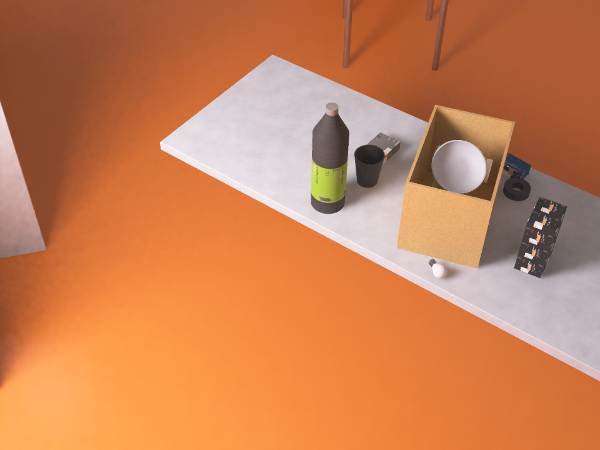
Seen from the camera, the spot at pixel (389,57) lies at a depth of 368cm.
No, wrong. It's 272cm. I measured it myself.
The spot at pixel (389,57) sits 272cm from the camera.
